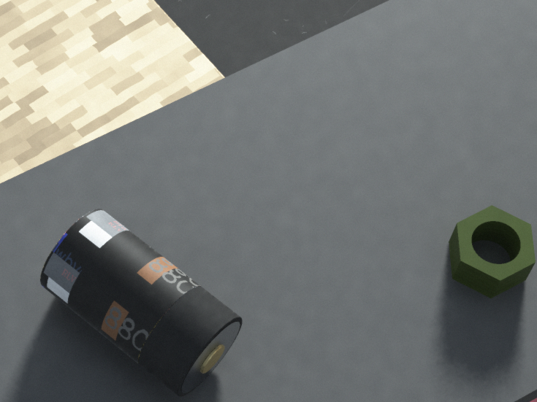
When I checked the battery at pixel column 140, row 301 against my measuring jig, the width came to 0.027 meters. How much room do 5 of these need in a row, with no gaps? 0.135 meters
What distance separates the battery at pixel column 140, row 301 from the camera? 0.442 meters
